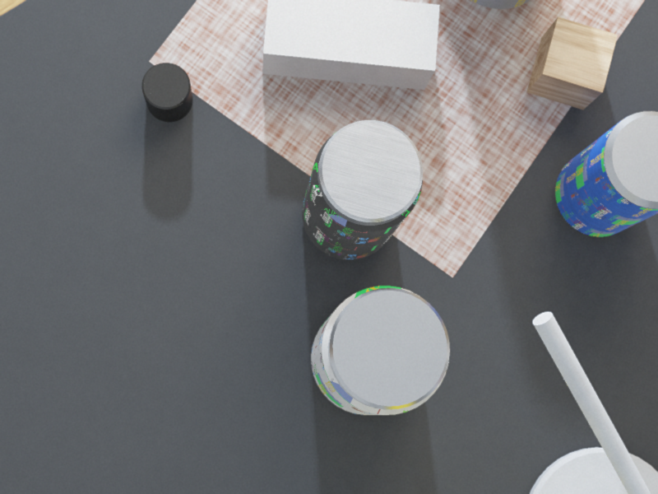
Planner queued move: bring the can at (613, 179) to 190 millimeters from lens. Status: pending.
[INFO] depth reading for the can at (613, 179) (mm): 709
